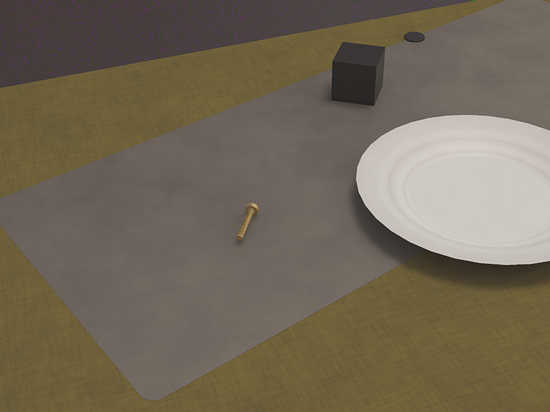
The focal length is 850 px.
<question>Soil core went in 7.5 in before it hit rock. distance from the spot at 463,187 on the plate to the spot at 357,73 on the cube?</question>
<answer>Roughly 6 in.</answer>
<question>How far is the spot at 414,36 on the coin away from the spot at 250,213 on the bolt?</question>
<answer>Roughly 13.1 in.</answer>
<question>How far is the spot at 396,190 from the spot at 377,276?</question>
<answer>Roughly 3.5 in.</answer>
